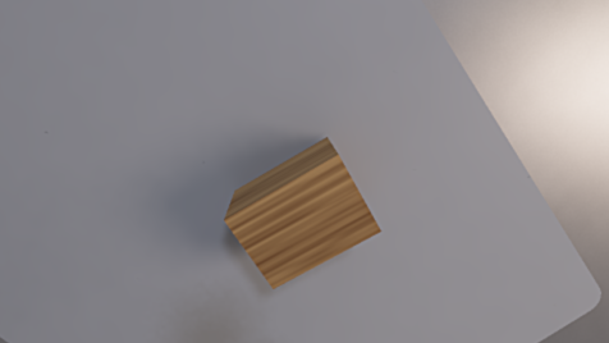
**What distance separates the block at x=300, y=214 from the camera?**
143 mm from the camera.

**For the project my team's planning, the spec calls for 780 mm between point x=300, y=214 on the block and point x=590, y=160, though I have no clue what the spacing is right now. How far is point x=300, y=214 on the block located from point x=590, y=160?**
It's about 149 mm.

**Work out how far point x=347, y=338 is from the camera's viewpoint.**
About 203 mm.

